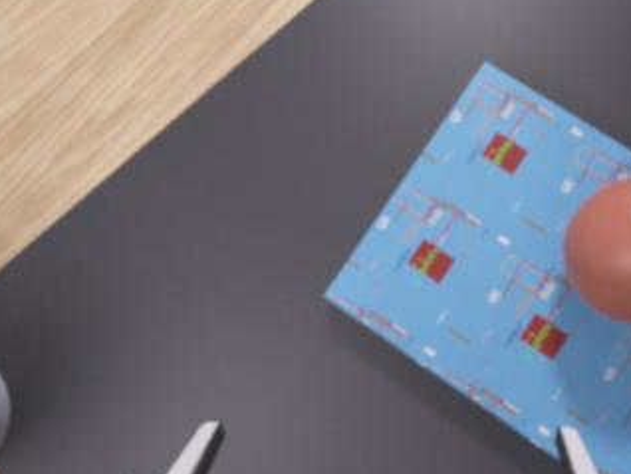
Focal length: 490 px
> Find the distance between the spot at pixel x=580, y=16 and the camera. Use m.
Maybe 0.229 m.
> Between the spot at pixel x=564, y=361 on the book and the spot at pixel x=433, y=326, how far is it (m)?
Around 0.059 m, point to point.
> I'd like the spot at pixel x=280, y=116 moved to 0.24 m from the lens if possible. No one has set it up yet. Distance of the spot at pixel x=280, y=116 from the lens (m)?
I'd estimate 0.264 m.
